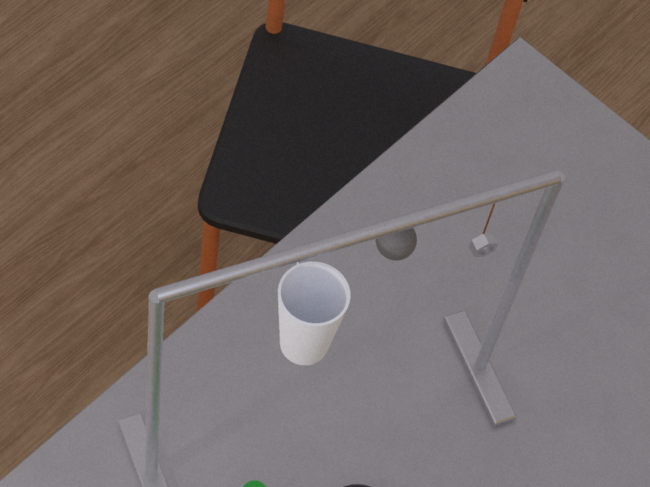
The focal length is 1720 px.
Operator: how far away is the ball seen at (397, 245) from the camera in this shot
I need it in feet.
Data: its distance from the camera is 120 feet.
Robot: 120 feet can't be right. It looks like about 5.8 feet.
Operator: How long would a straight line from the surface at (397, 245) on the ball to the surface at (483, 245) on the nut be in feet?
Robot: Around 0.4 feet.
